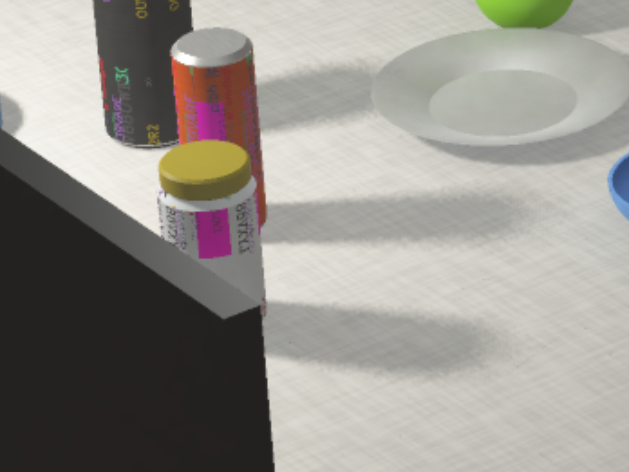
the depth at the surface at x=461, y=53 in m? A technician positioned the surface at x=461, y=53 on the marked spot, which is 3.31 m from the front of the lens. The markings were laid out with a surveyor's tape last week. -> 3.31 m
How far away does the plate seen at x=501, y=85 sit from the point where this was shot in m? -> 3.28 m
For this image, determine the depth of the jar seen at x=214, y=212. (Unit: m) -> 2.95 m
